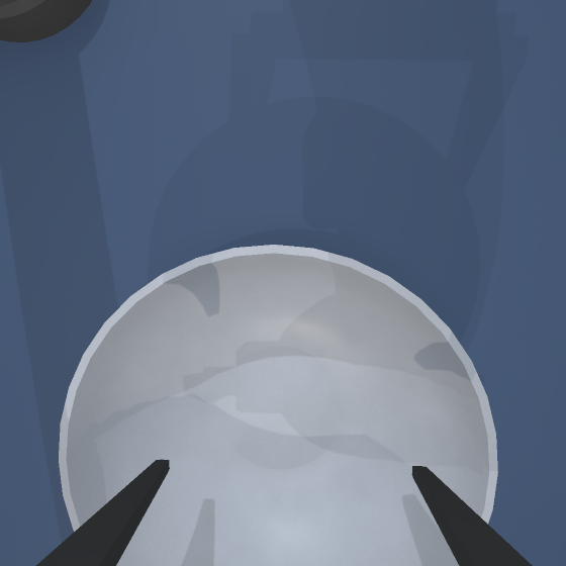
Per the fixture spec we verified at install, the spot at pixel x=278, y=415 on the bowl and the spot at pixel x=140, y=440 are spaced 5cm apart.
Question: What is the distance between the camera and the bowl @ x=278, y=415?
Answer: The camera is 14cm from the bowl @ x=278, y=415.

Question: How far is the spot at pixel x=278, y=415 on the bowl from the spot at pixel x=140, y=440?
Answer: The answer is 5cm.

